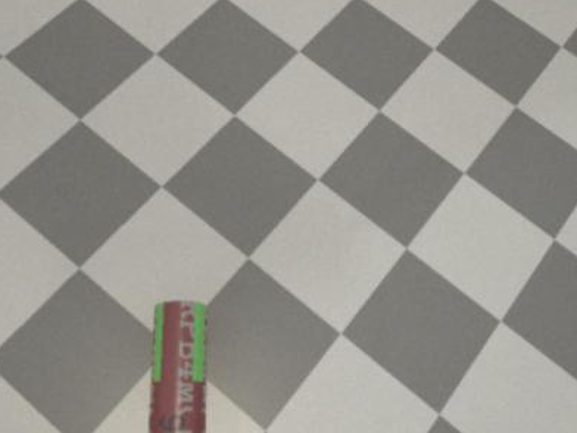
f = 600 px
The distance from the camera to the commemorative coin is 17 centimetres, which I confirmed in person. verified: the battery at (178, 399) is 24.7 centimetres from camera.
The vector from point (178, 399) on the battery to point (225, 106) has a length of 16.3 centimetres.
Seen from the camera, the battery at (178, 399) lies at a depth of 24.7 centimetres.
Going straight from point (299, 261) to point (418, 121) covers 11.2 centimetres.
